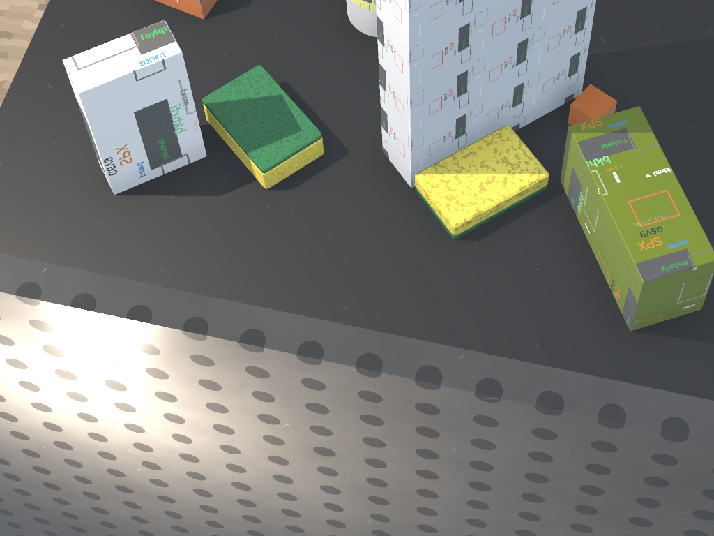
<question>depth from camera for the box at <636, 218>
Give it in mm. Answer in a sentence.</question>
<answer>It's 1220 mm away.</answer>
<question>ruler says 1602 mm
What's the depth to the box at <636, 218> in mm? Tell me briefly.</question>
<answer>Depth: 1602 mm.</answer>
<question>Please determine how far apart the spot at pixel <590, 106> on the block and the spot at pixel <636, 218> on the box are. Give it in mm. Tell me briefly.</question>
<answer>228 mm</answer>
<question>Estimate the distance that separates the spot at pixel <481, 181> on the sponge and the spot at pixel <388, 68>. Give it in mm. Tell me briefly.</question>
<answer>203 mm</answer>
